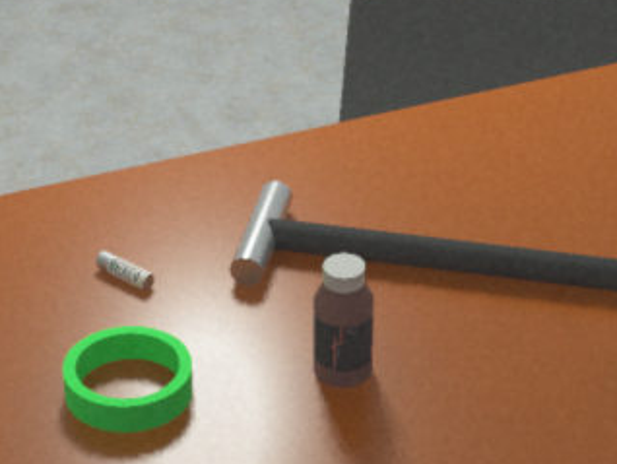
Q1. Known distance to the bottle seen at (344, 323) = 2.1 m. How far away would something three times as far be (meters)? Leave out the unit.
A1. 6.3

